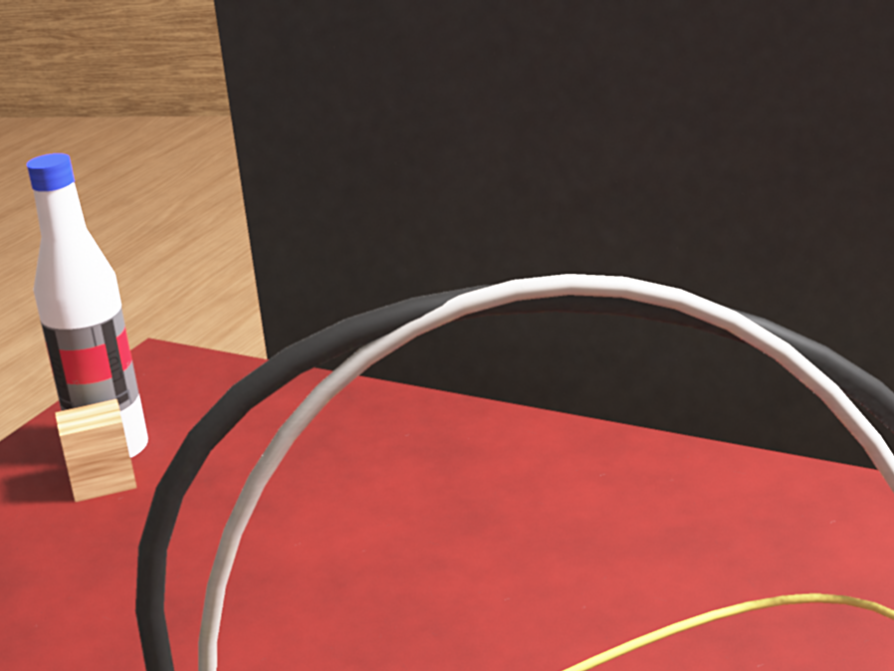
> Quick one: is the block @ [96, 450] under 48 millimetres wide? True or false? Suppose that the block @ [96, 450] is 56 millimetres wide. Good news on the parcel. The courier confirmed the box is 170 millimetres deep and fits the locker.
false
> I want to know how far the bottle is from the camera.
1233 millimetres
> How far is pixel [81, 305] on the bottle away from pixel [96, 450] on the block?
130 millimetres
